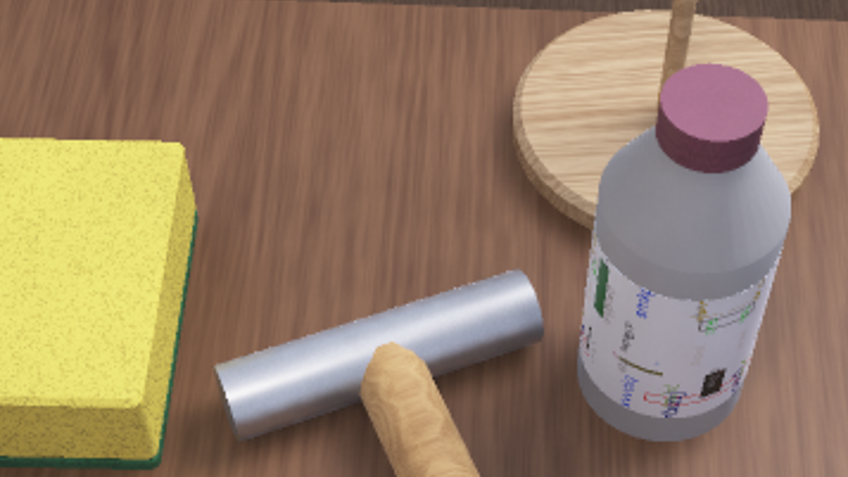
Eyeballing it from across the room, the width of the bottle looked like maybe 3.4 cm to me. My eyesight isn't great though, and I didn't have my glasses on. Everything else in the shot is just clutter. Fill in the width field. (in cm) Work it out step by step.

Depth ≈ 45.4 cm
Opposite edges: (595, 230), (773, 274)
Size in the image = √((773 - 595)² + (274 - 230)²) = 183 px
Focal length ≈ 1530 px
Physical size = depth × size in the image / focal length = 45.4 × 183 / 1530 = 5.4 cm
